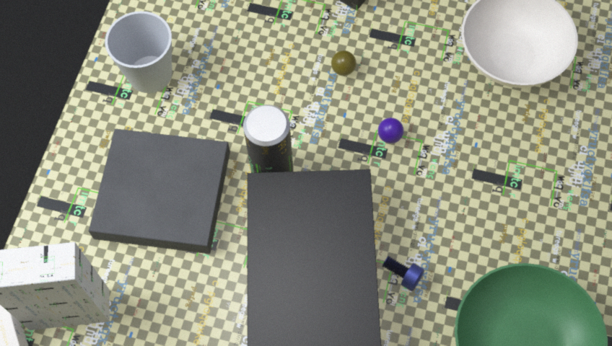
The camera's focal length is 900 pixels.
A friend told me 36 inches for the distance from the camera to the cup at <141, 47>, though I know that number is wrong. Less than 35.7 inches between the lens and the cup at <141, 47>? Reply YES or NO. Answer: NO
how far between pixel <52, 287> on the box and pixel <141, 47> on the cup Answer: Around 15.4 inches
